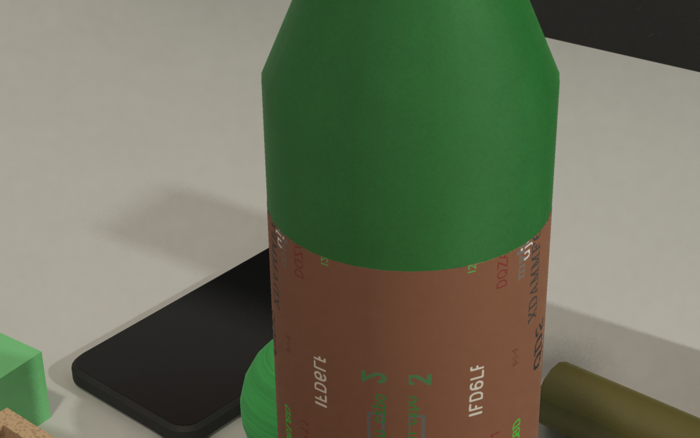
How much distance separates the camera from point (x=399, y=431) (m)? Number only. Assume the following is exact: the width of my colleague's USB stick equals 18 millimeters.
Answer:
0.383
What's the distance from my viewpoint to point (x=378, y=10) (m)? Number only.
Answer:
0.338
